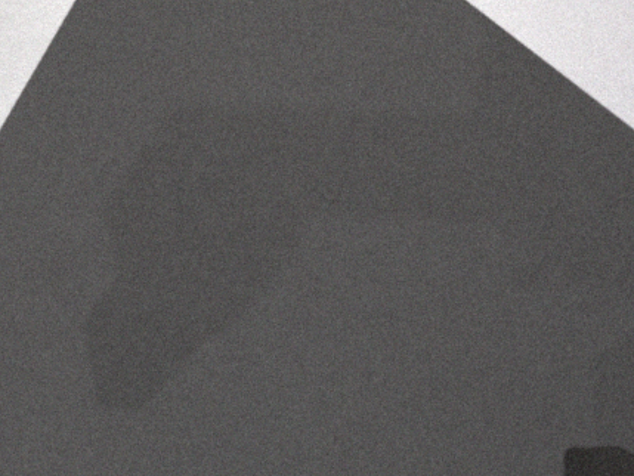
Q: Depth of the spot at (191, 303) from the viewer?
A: 4.9 in
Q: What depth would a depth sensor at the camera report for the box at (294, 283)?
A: 4.8 in
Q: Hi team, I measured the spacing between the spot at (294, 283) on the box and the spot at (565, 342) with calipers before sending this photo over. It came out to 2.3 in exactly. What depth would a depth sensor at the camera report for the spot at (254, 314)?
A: 4.8 in
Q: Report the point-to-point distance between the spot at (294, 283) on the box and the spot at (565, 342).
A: 2.3 in
